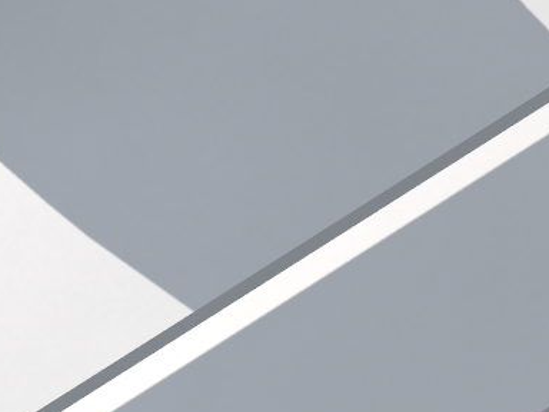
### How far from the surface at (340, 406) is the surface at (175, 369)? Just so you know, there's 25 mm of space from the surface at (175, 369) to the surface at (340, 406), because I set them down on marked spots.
25 mm

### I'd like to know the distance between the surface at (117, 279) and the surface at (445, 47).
39 mm

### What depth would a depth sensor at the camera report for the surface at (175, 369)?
465 mm

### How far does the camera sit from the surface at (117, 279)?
303 mm

